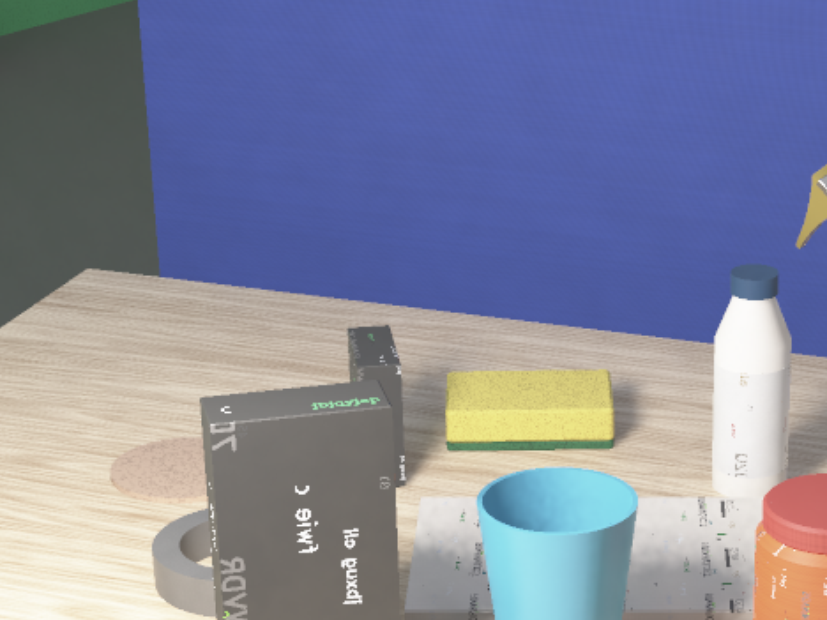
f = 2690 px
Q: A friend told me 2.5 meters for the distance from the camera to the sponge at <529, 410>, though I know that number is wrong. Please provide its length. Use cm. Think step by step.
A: Distance: about 177.0 cm
Edge pixels: (445, 411), (612, 409)
Apparent span = sqrt((612 - 445)^2 + (411 - 409)^2) = 167 px
Physical span = distance * apparent span / focal length = 177.0 * 167 / 2690 = 11.0 cm
